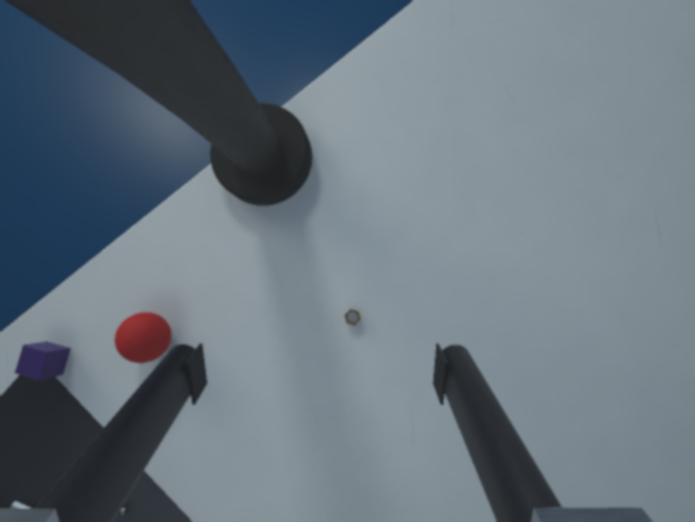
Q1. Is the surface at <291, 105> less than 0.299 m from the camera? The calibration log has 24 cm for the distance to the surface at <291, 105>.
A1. Yes.

